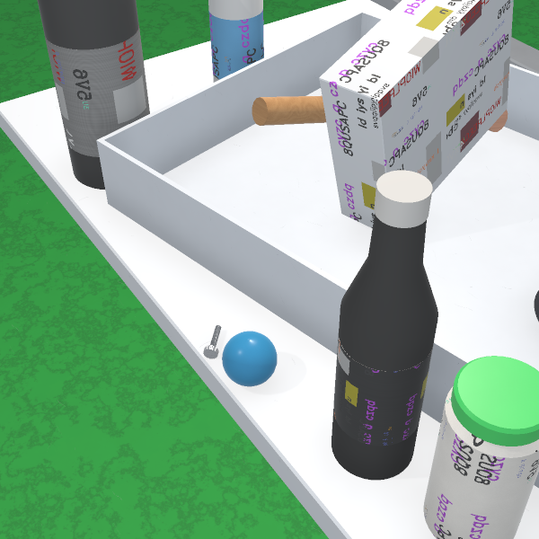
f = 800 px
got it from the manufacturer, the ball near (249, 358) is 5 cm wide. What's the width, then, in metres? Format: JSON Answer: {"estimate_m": 0.05}
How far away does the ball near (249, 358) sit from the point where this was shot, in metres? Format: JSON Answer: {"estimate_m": 0.716}
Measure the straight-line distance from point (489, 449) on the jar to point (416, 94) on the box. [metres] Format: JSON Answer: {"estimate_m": 0.38}
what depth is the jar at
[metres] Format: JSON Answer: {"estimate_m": 0.53}
